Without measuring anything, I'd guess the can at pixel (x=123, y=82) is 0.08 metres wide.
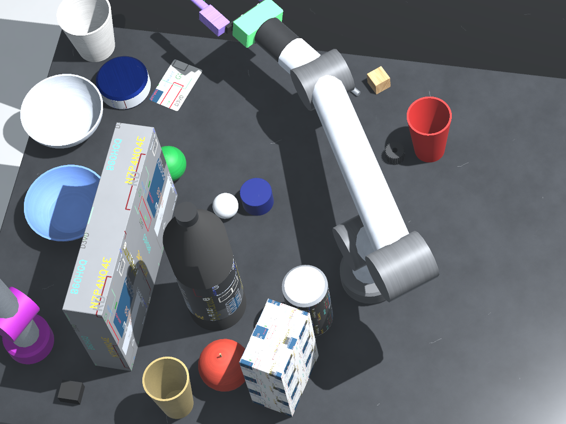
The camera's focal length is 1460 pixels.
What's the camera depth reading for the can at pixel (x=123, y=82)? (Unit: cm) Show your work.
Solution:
Physical size ≈ 8.3 cm
Edge pixels: (100, 93), (147, 71)
Size in pixels = √((147 - 100)² + (93 - 71)²) = 52 px
Depth = focal length · physical size / size in pixels = 1460 · 8.3 / 52 = 233.0 cm
